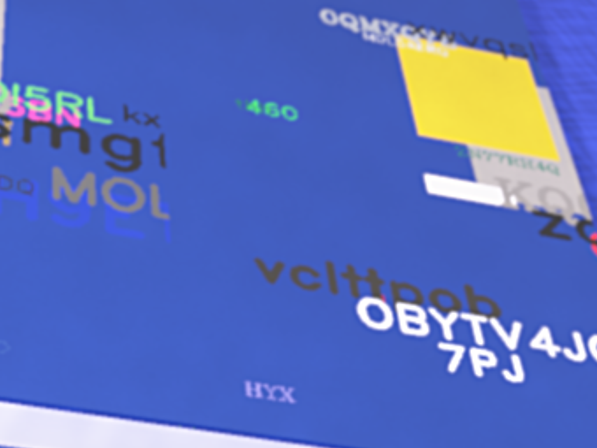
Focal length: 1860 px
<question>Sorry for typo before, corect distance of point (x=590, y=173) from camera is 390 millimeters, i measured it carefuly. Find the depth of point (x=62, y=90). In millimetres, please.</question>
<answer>330 millimeters</answer>
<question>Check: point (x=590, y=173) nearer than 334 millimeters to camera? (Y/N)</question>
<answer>N</answer>
